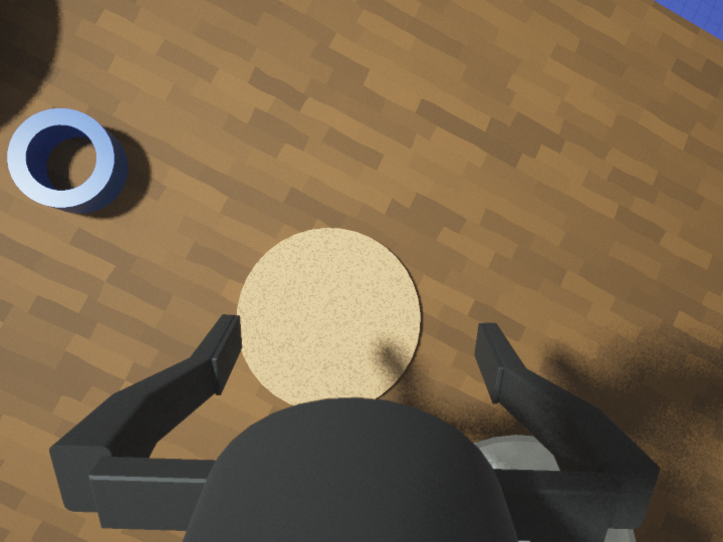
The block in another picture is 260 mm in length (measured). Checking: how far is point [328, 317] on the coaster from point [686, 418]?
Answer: 219 mm
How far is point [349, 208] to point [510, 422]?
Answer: 150 mm
